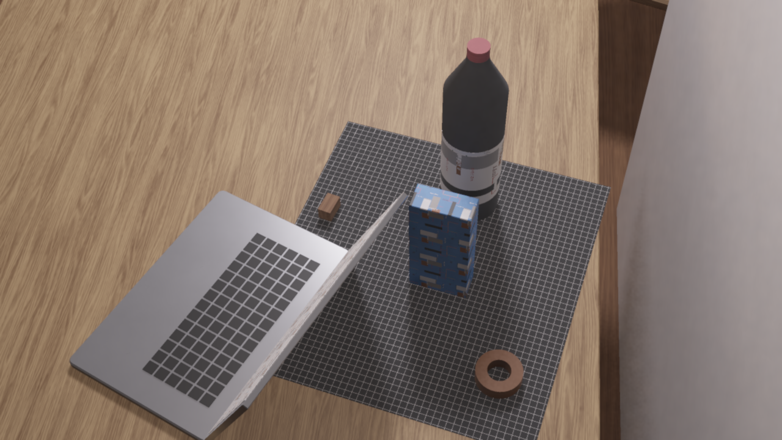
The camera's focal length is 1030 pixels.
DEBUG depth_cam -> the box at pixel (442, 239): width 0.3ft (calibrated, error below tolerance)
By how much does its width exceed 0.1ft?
It works out to 0.2ft.

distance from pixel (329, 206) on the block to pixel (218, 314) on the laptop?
Straight line: 0.8ft.

